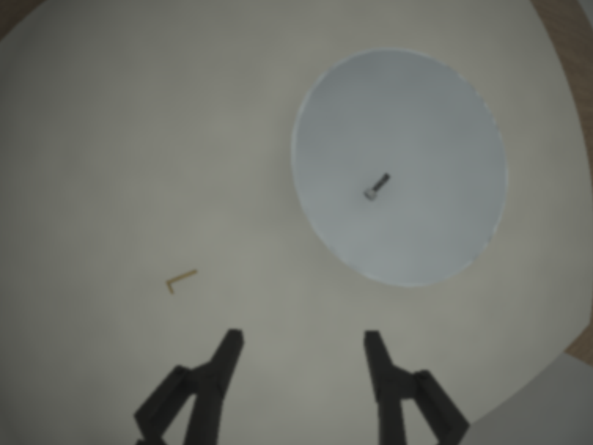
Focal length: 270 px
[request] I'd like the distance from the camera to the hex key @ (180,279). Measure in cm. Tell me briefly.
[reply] About 21.9 cm from the camera.
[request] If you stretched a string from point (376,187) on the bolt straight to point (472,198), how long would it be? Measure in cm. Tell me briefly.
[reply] The distance is about 9.3 cm.
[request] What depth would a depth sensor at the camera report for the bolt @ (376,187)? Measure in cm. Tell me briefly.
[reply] Estimated at 21.9 cm.
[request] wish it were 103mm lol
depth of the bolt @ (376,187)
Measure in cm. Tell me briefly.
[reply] I'd say 21.9 cm.
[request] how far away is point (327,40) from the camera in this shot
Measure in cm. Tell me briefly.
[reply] Close to 22.1 cm.
